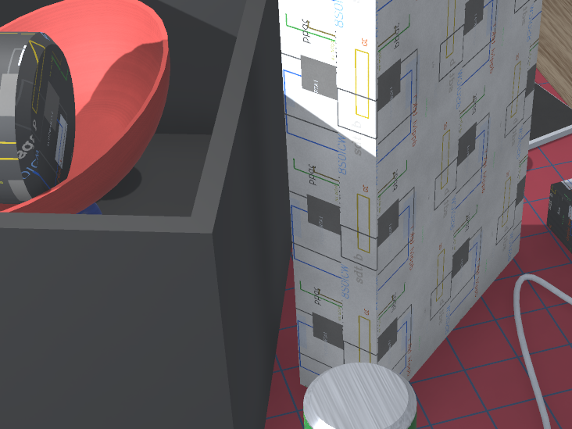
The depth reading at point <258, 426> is 0.702 meters.
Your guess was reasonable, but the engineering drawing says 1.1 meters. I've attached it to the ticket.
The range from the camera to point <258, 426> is 1.1 meters.
